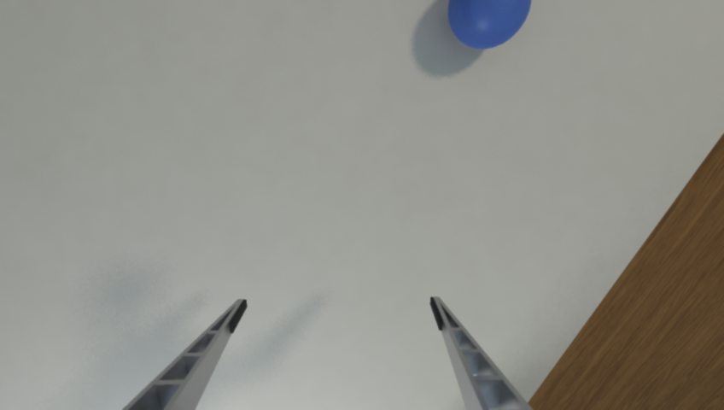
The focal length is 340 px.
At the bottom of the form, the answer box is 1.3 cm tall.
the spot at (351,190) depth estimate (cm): 23.8
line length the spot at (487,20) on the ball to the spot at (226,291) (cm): 25.1
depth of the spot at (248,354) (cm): 28.3
